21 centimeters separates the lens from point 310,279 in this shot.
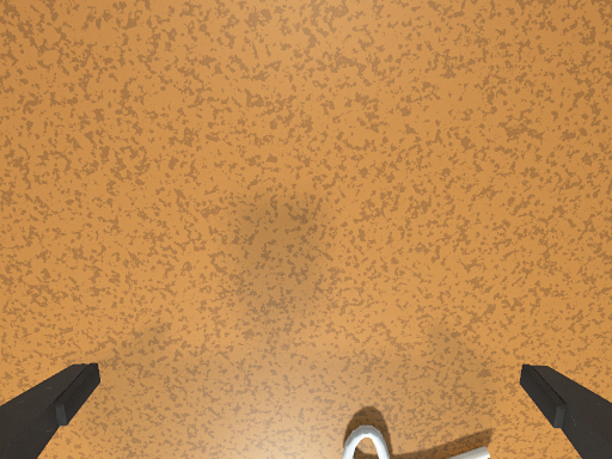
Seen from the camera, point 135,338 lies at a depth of 22 centimeters.
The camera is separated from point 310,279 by 21 centimeters.
